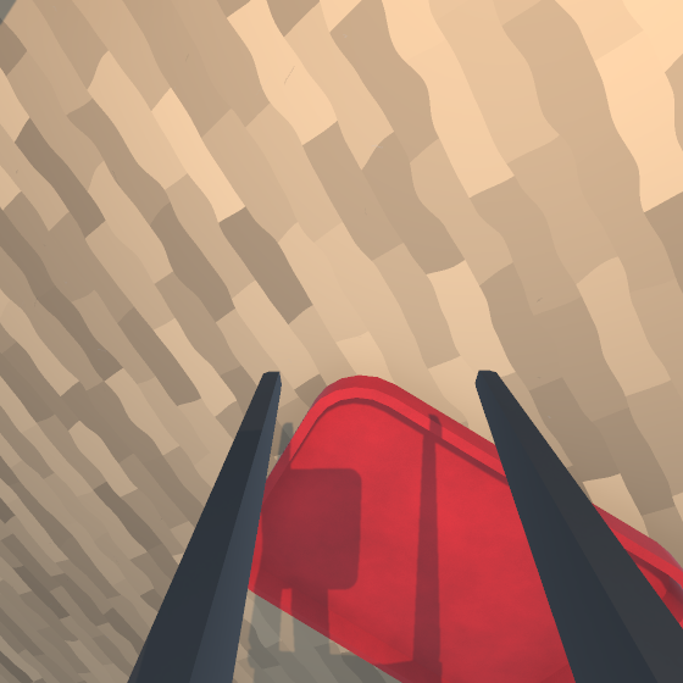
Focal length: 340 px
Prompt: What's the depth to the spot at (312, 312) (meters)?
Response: 0.2

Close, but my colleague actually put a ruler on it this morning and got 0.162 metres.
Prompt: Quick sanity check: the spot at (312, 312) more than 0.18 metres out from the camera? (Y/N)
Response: N

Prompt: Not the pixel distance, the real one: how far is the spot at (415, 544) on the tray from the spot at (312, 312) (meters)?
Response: 0.138

